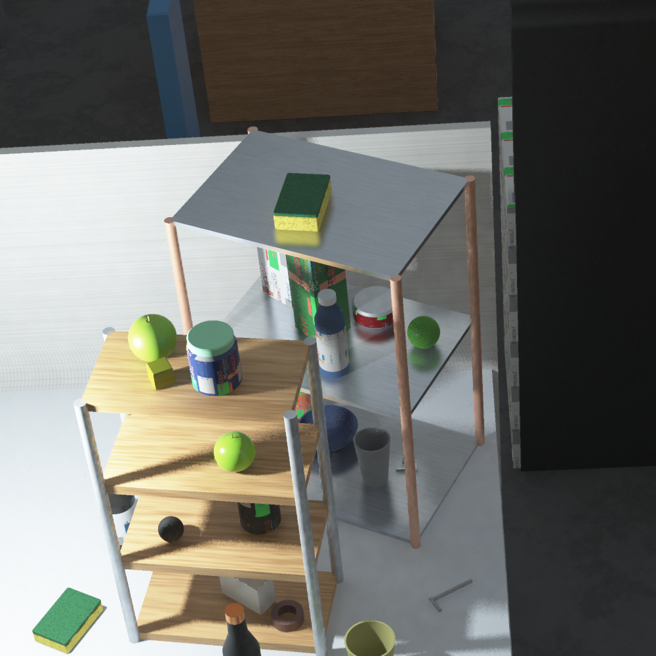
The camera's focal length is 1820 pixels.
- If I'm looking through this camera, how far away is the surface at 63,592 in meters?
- 3.16 m
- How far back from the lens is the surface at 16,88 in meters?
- 5.74 m
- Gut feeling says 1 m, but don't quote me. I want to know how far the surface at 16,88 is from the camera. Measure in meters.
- 5.74 m
